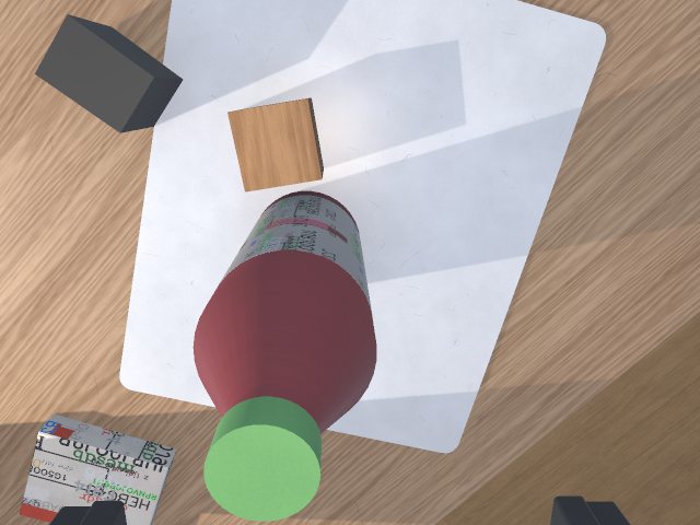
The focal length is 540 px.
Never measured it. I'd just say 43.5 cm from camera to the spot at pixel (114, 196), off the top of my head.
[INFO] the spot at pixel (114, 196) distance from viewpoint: 33.9 cm
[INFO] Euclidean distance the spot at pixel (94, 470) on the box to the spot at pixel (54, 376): 7.1 cm
